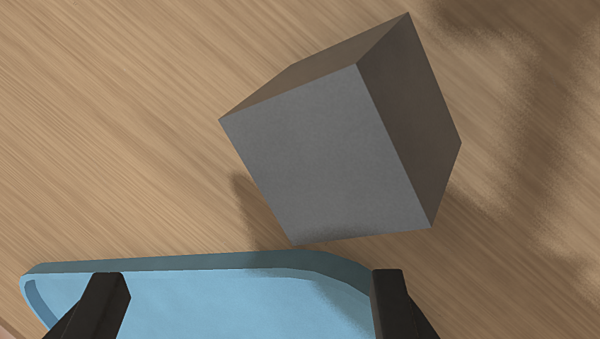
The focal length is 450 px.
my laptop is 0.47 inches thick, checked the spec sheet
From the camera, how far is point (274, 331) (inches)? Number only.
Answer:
8.7
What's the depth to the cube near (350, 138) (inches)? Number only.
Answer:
3.8
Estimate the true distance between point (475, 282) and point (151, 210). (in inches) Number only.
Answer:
5.9
